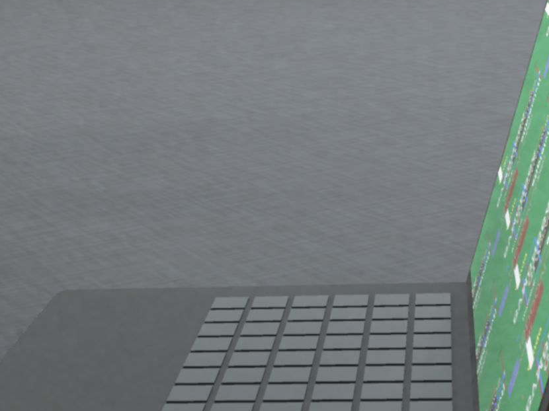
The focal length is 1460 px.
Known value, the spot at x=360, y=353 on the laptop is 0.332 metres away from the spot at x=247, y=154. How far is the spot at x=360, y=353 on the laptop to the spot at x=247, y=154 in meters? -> 0.332 metres.
